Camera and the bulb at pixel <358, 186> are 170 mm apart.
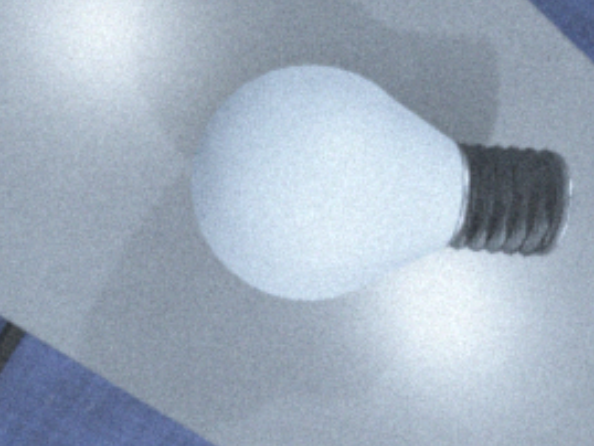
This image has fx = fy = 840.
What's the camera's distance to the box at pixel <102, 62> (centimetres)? 20.3 centimetres
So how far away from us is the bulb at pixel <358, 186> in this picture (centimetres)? 17 centimetres
